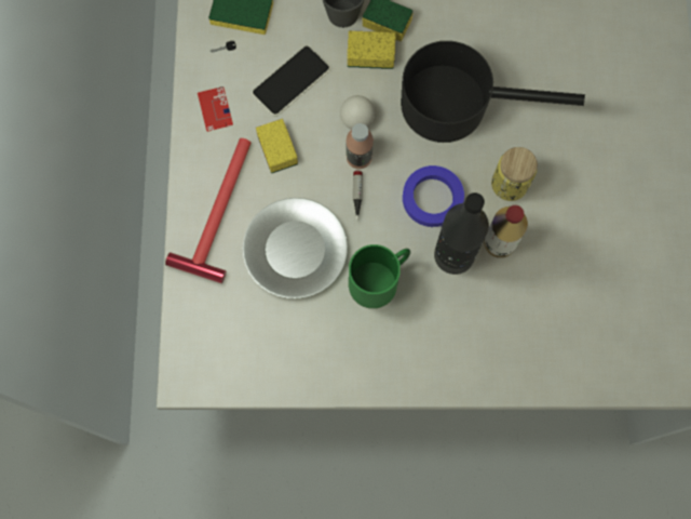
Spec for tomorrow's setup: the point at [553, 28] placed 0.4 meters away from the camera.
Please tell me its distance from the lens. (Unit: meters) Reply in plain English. Close to 1.92 meters.
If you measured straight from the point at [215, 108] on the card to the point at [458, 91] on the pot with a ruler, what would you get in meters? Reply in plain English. It comes to 0.47 meters.
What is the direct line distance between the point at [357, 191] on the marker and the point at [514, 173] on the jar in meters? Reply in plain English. They're about 0.29 meters apart.
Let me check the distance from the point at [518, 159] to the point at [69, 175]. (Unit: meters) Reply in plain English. It comes to 0.84 meters.
